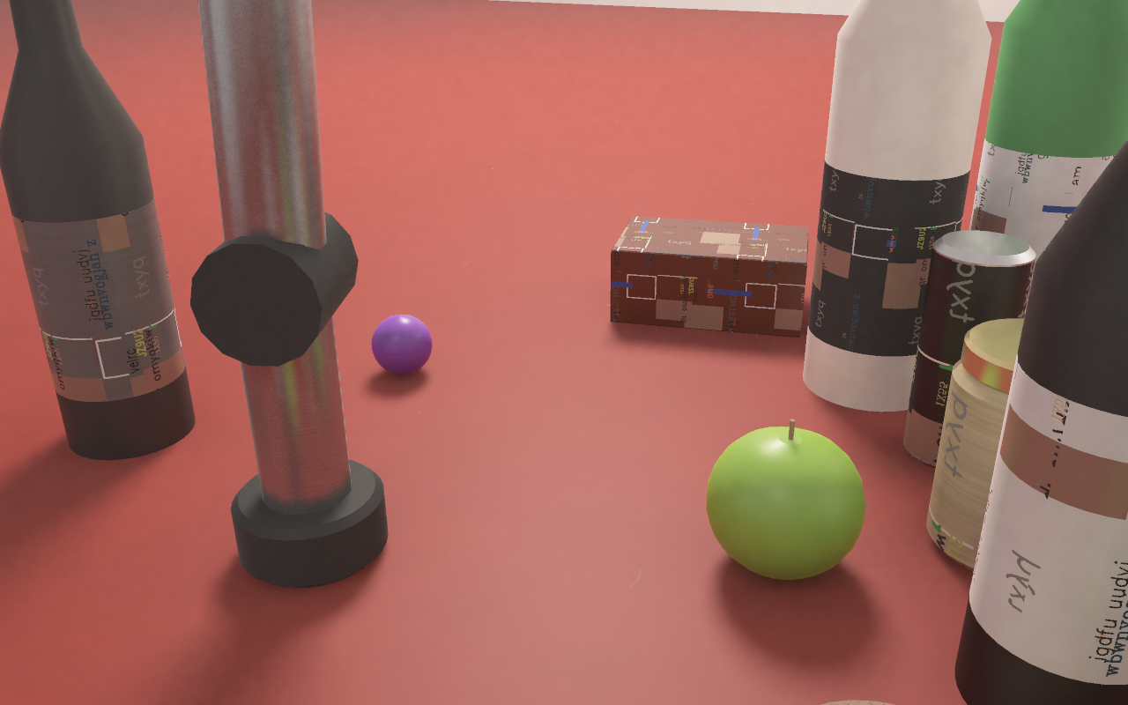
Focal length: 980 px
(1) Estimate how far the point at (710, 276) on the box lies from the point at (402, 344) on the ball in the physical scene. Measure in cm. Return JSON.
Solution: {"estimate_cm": 24.3}
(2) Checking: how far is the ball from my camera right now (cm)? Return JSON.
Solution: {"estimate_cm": 68.1}
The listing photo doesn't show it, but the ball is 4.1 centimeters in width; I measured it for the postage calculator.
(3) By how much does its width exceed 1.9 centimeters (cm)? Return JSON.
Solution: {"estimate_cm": 2.2}
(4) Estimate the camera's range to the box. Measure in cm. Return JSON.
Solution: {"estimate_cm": 75.6}
